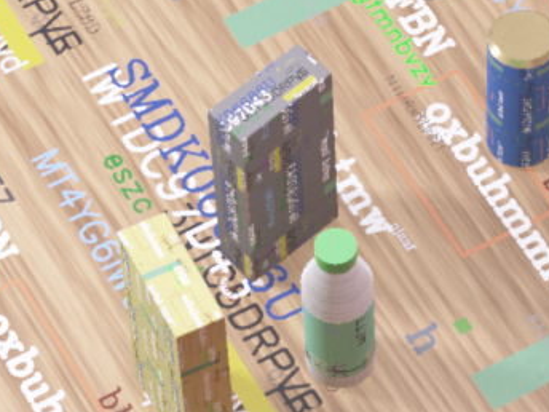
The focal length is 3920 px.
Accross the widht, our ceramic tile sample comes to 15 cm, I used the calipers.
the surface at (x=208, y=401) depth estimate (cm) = 273
